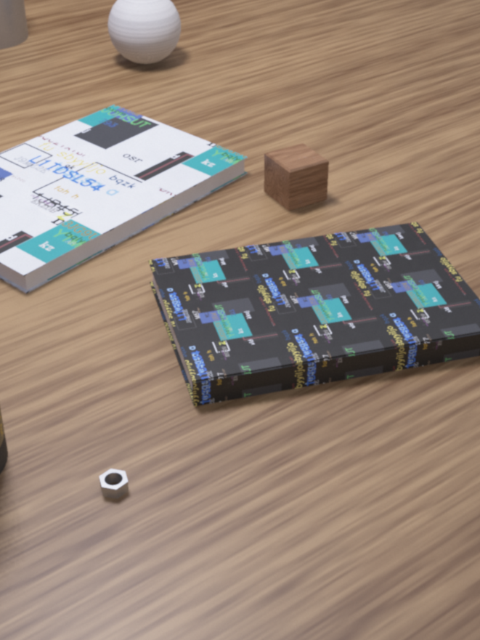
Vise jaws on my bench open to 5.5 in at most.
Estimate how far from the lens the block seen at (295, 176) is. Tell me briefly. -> About 28.3 in.
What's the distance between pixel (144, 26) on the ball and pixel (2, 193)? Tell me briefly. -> roughly 10.5 in
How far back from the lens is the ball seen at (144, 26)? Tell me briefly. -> Roughly 35.9 in from the viewpoint.
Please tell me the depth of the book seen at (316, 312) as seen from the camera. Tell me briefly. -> About 23.7 in.
